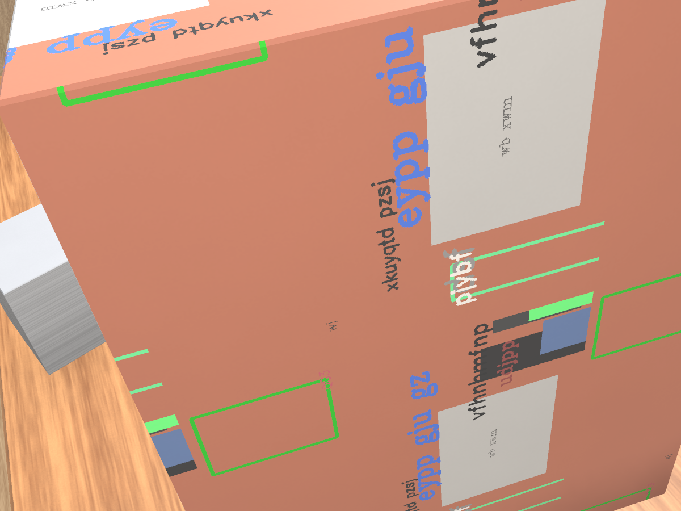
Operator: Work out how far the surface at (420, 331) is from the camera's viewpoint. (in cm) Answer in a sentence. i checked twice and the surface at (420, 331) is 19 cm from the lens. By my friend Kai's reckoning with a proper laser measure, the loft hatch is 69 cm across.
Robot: Measured from the camera, the surface at (420, 331) is 19cm away.
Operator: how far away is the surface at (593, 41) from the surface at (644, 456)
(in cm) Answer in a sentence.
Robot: Taking depth into account, the surface at (644, 456) and the surface at (593, 41) are 17.4cm apart.
